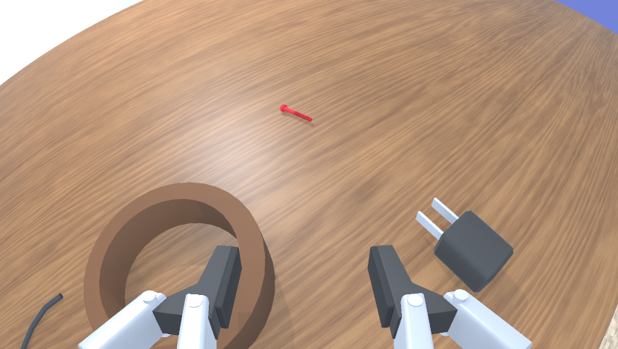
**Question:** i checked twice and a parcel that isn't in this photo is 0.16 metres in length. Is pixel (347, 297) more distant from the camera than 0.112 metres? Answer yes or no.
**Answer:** Yes.

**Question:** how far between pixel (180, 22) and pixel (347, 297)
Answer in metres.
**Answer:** 0.436 metres.

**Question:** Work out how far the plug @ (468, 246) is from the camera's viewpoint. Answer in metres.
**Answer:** 0.125 metres.

